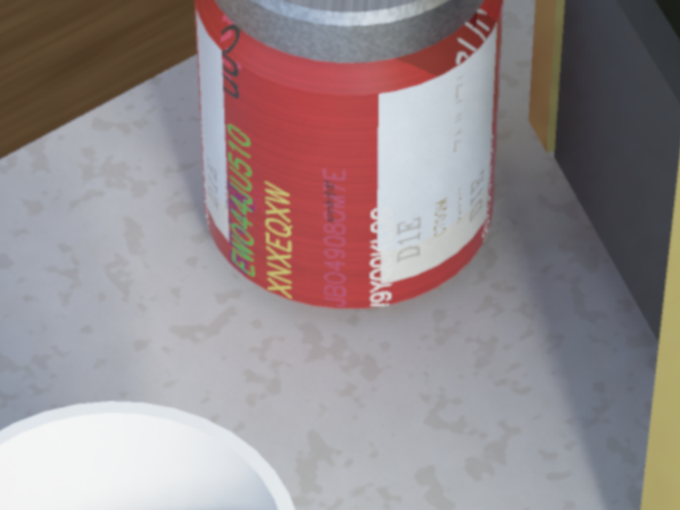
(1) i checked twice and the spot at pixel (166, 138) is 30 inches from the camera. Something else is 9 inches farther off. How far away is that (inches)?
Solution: That comes to 39 inches.
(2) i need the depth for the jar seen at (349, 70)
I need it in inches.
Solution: That's 26.1 inches.
